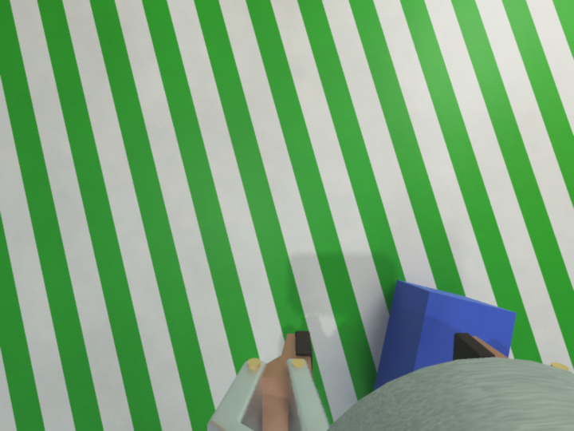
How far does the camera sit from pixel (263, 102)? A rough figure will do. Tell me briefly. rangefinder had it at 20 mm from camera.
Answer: About 20 cm, going by the photo. Is 20 mm a typo?
